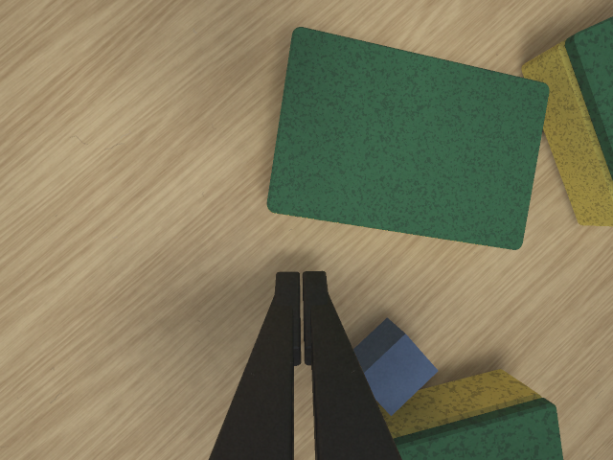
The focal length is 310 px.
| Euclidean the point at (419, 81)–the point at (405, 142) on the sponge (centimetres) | 2.5 |
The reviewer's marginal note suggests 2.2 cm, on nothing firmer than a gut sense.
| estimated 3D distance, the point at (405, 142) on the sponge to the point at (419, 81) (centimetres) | 2.5 |
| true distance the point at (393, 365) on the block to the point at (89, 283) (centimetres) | 13.8 |
